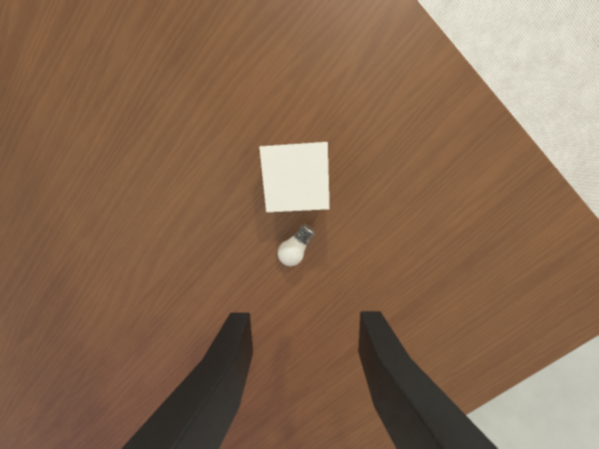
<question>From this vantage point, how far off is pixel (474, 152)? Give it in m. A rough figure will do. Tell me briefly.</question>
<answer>It's about 0.2 m away.</answer>
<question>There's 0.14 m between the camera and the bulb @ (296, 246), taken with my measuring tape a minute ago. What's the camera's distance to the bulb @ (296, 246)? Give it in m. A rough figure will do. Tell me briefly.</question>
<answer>That's given as 0.14 m.</answer>
